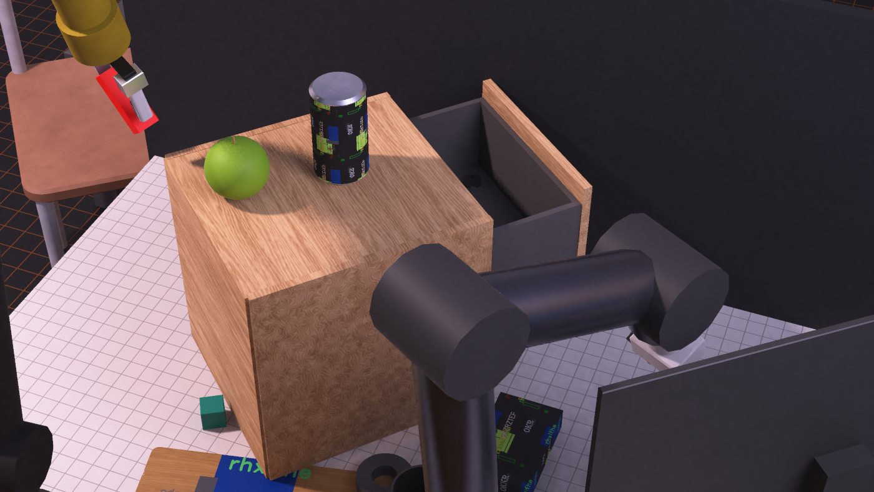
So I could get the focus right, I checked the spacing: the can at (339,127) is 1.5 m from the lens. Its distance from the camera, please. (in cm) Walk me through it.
Distance from the camera = 150.0 cm (from the question)
There's nothing to calculate: the depth is 150.0 cm.
